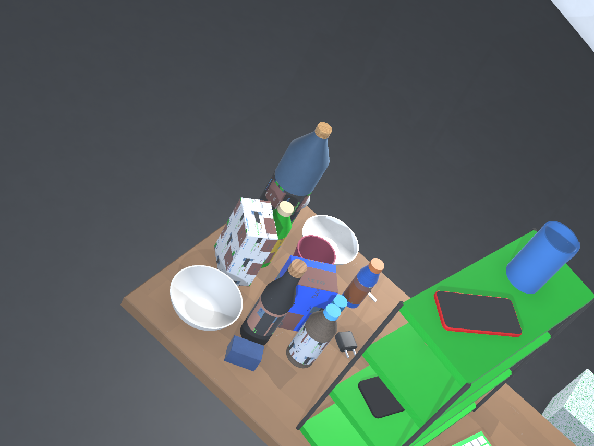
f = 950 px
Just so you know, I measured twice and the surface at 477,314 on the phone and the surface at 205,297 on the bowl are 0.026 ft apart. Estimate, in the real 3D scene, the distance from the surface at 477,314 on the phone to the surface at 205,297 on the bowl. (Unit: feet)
That 0.026 ft doesn't fit this picture. I'd estimate 1.9 ft.
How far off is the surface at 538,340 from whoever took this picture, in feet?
5.7 ft
